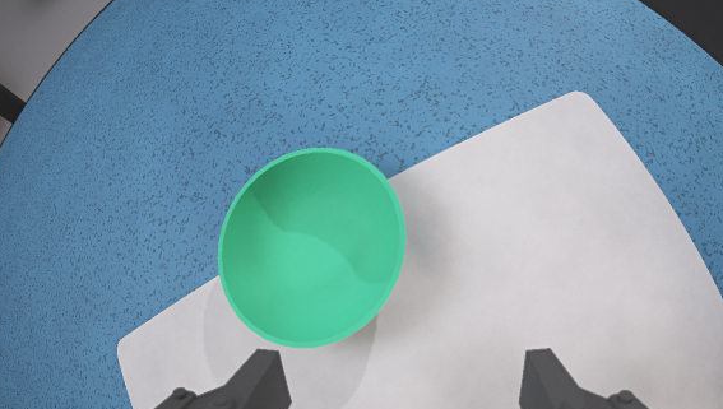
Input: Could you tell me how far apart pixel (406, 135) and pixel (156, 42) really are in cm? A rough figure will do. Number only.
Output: 35
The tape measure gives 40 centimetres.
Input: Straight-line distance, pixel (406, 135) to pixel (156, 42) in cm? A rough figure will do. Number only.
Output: 40
